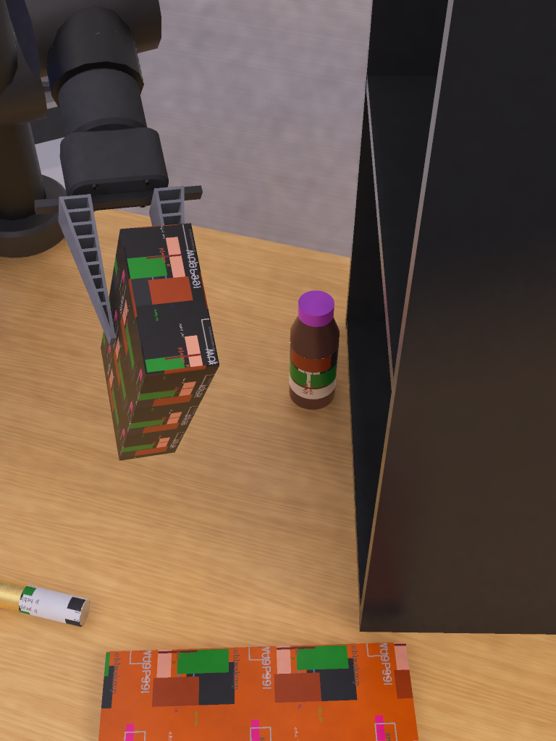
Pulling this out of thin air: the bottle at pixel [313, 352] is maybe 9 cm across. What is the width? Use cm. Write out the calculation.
Depth ≈ 82.4 cm
Opposite edges: (290, 348), (337, 351)
Size in pixels = √((337 − 290)² + (351 − 348)²) = 47 px
Focal length ≈ 960 px
Real size = depth × size in pixels / focal length = 82.4 × 47 / 960 = 4.0 cm
